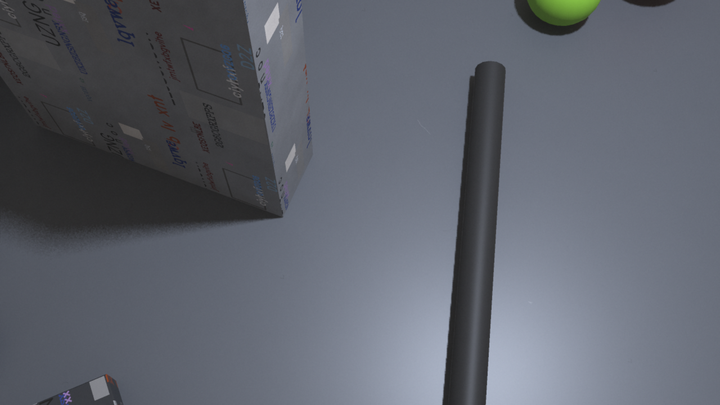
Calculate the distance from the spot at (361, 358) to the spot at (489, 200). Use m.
~0.15 m
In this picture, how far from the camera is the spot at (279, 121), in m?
~0.46 m
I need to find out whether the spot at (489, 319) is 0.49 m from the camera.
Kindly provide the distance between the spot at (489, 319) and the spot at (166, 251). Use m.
~0.24 m
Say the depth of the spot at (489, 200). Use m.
~0.54 m
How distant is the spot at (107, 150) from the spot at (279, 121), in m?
~0.19 m
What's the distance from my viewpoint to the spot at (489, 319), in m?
~0.51 m
